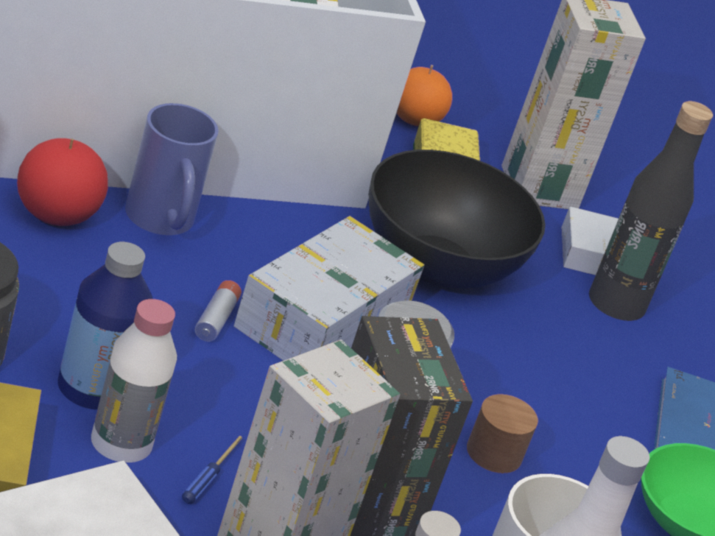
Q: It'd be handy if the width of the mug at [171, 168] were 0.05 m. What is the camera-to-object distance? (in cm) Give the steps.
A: Real span ≈ 6.5 cm
Opposite edges: (136, 160), (205, 177)
Span in the image = √((205 - 136)² + (177 - 160)²) = 71 px
Focal length ≈ 2140 px
Distance = focal length · real span / span in the image = 2140 · 6.5 / 71 = 195.9 cm
